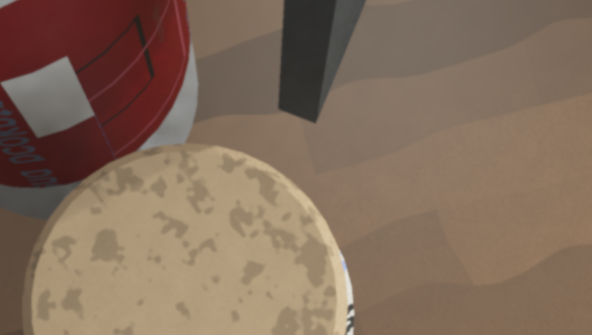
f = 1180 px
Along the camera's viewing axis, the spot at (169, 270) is 0.202 m out.
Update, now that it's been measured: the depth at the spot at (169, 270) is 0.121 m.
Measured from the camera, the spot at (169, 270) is 0.121 m away.
